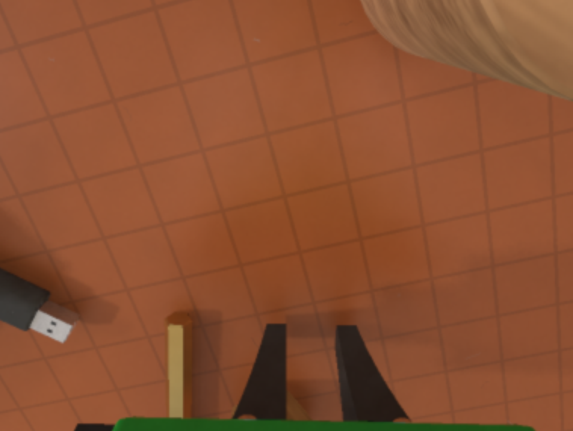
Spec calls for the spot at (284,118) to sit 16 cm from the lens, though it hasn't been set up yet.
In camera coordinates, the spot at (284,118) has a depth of 13 cm.
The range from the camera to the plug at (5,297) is 14.4 cm.
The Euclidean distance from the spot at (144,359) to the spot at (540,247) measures 14.1 cm.
